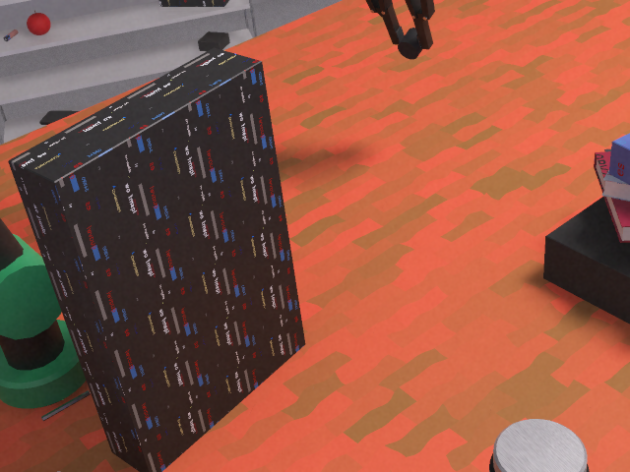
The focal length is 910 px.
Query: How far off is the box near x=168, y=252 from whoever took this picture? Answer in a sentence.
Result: It's about 72 centimeters away.
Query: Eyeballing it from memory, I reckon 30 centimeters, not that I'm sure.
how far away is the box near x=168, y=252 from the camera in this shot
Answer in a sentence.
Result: Its depth is about 72 centimeters.
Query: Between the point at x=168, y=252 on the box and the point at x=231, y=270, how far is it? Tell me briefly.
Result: roughly 8 centimeters
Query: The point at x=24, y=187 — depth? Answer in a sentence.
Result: That's 65 centimeters.
